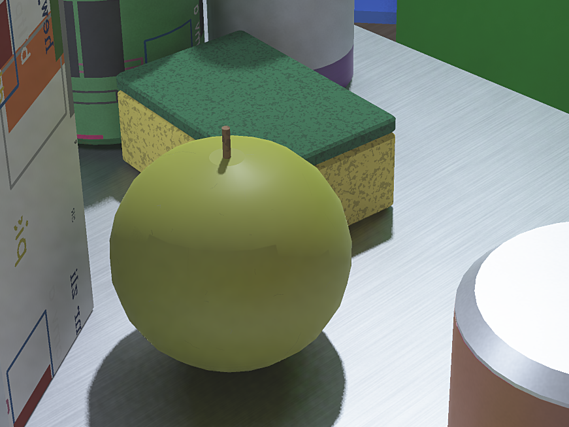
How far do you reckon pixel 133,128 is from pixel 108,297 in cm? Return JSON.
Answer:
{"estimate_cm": 8.3}
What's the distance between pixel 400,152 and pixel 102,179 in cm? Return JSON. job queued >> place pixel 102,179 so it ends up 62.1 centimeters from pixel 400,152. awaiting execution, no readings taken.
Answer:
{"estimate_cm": 11.7}
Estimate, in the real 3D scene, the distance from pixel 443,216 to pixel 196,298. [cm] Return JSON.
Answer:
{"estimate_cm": 14.5}
